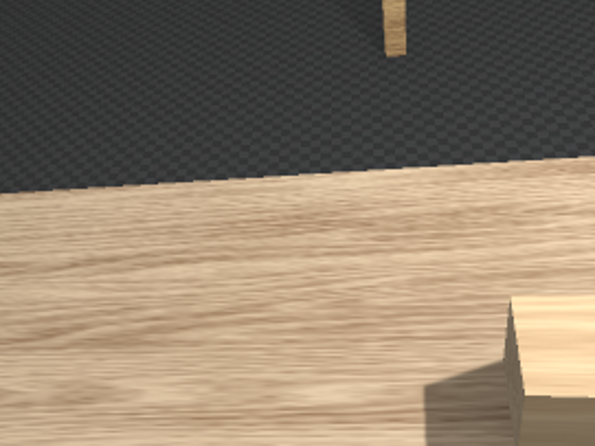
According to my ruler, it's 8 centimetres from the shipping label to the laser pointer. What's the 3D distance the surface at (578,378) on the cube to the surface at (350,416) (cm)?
6.9 cm.
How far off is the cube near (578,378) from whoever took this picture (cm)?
19.6 cm.
